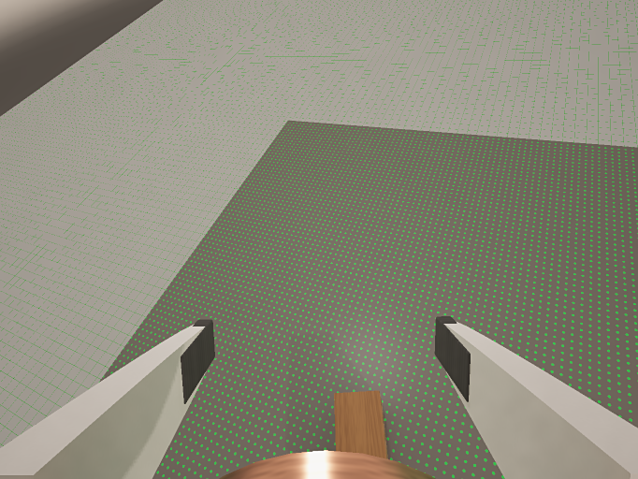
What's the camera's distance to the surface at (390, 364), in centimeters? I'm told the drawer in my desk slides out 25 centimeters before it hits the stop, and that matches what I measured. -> Looks like 44.9 cm.
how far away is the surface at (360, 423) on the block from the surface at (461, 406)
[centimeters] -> They're about 12 cm apart.
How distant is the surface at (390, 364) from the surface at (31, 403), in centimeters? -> About 178.9 cm.
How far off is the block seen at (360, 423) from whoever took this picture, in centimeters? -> 37.2 cm, roughly.
